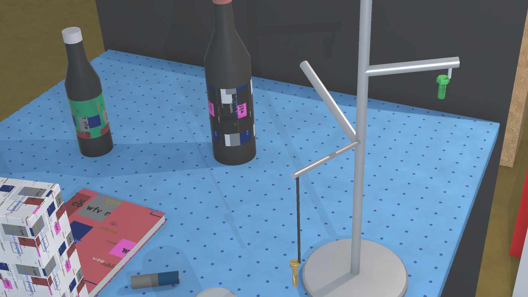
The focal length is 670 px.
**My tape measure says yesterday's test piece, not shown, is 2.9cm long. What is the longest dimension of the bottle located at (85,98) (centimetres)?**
23.6

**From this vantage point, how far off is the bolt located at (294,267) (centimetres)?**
72.9

